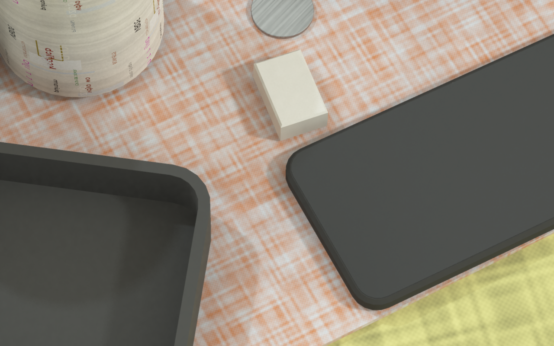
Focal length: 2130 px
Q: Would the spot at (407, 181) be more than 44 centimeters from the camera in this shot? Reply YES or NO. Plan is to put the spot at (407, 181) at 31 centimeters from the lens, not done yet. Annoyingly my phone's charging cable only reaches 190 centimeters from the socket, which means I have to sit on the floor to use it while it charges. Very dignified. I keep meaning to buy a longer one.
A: YES
